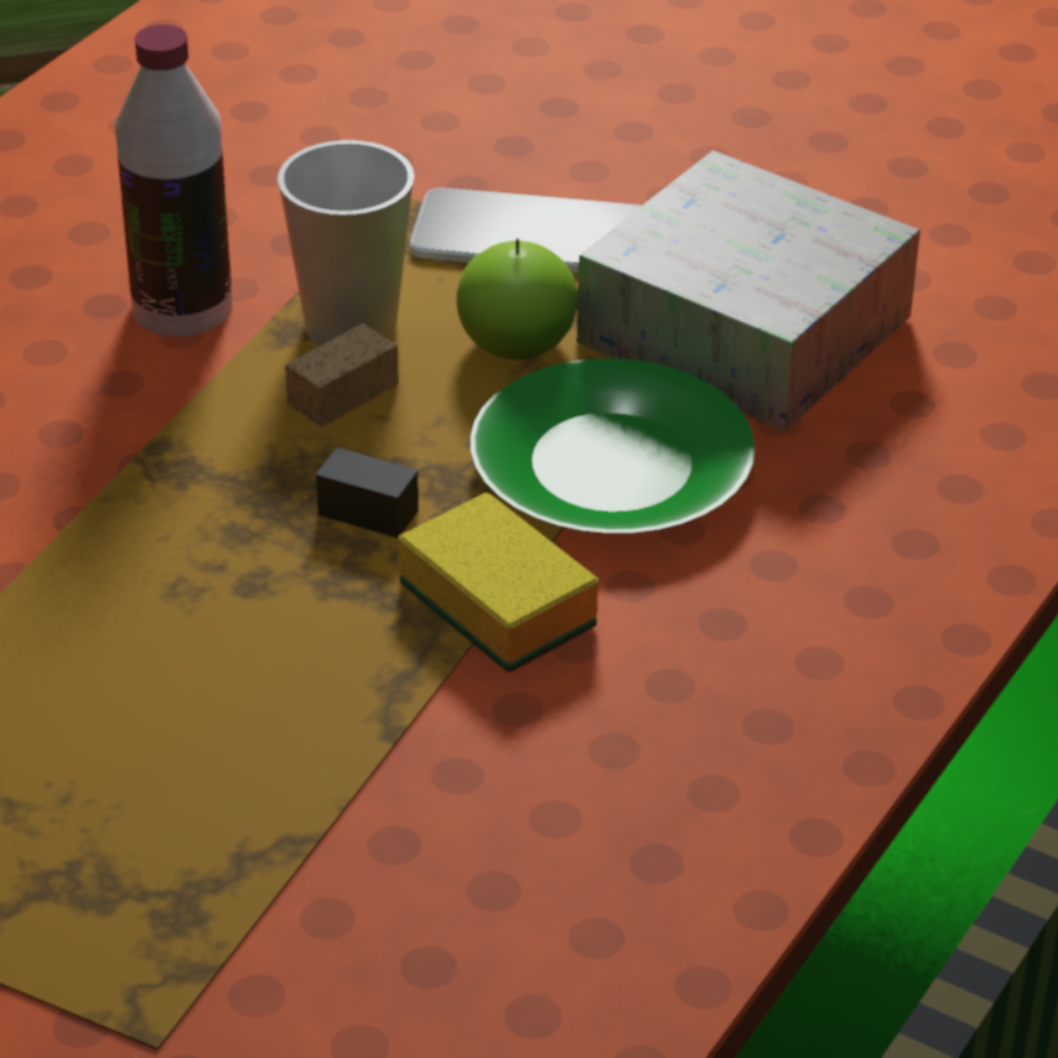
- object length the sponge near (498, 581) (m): 0.1
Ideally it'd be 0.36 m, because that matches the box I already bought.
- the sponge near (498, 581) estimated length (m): 0.1
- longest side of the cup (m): 0.11
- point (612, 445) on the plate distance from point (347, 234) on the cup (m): 0.19
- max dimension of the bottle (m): 0.19
